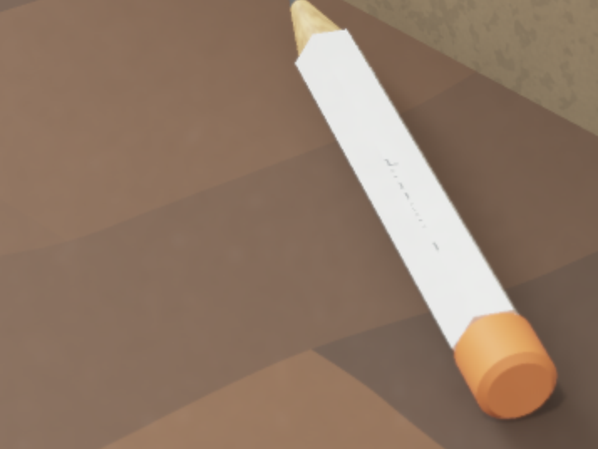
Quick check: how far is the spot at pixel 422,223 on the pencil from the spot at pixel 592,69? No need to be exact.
5 cm
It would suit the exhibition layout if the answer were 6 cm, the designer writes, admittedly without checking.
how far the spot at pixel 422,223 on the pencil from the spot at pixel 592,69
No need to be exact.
5 cm
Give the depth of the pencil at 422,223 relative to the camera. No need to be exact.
32 cm
